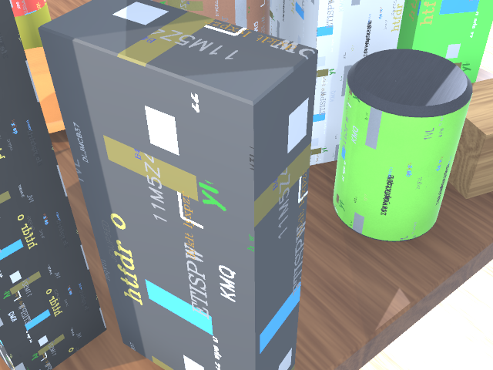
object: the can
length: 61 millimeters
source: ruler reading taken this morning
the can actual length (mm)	61
